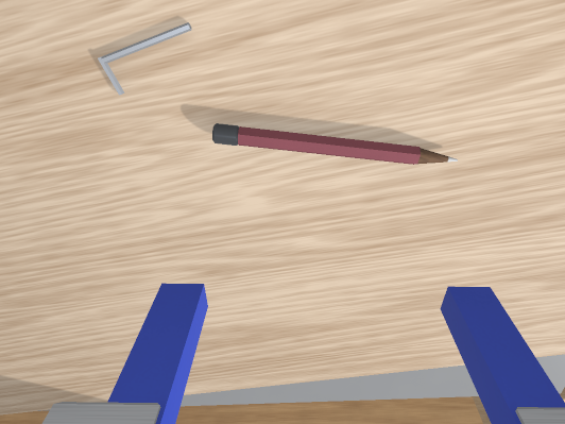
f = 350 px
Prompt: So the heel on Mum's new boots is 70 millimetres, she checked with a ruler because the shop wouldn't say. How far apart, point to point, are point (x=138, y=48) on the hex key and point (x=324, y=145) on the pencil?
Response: 102 millimetres

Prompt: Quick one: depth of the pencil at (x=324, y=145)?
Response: 185 millimetres

